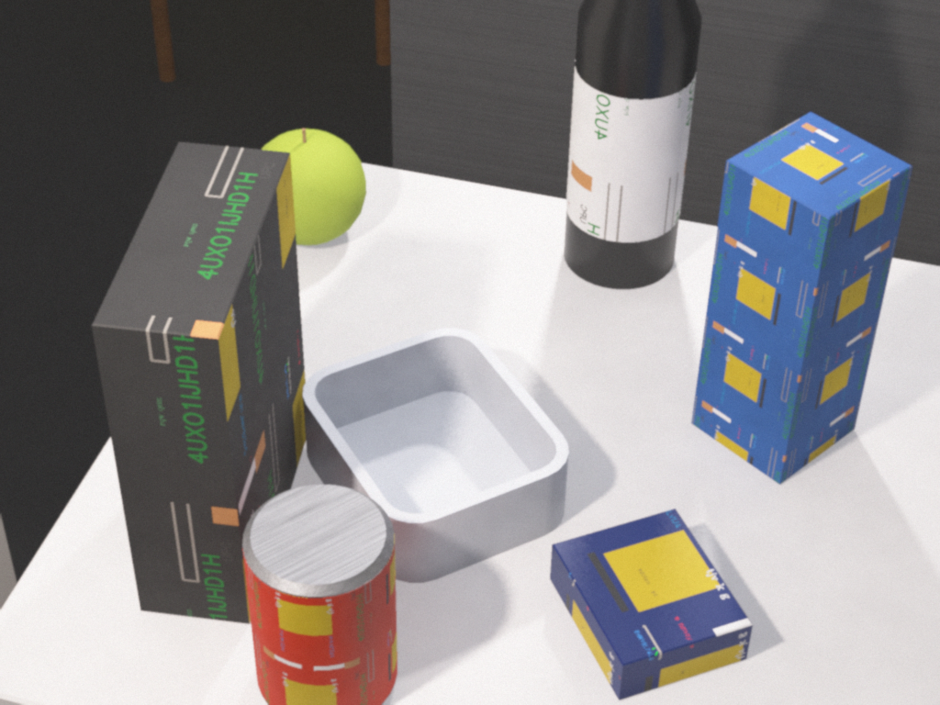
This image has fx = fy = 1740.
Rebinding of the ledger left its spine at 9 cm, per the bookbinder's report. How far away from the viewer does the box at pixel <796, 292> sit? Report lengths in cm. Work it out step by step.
True size ≈ 10.1 cm
Edges: (710, 279), (879, 316)
Size in the image = sqrt((879 - 710)^2 + (316 - 279)^2) = 173 px
Depth = focal length * true size / size in the image = 1740 * 10.1 / 173 = 101.6 cm
